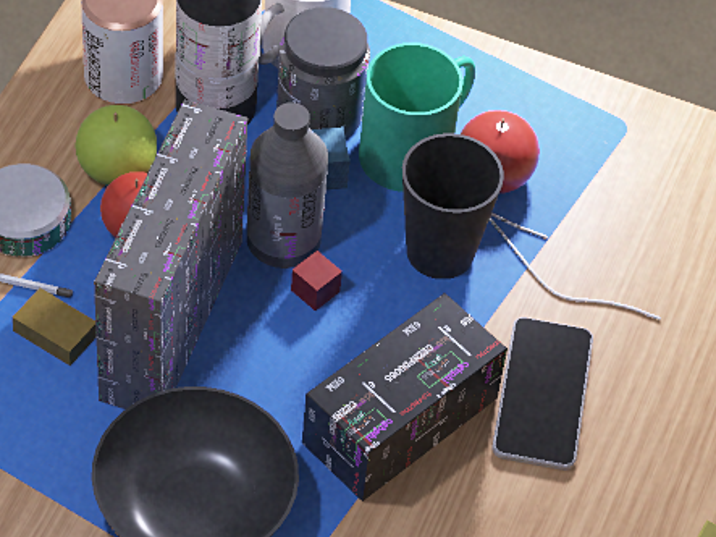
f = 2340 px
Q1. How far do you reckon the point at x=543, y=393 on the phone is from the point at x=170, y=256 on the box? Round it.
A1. 0.4 m

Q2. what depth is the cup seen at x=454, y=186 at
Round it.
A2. 2.1 m

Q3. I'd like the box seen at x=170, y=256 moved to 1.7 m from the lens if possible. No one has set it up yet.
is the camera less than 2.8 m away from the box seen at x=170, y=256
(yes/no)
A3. yes

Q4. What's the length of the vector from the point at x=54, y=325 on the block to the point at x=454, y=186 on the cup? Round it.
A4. 0.4 m

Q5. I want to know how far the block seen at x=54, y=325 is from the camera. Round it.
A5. 2 m

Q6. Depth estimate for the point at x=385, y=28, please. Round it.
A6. 2.3 m

